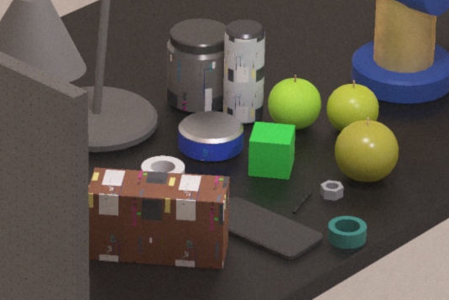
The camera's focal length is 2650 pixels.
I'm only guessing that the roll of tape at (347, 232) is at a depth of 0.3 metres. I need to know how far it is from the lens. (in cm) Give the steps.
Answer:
True span ~ 4.6 cm
Endpoints: (328, 232), (366, 232)
Apparent span = 366 - 328 = 38 px
Depth = focal length * true span / apparent span = 2650 * 4.6 / 38 = 320.8 cm
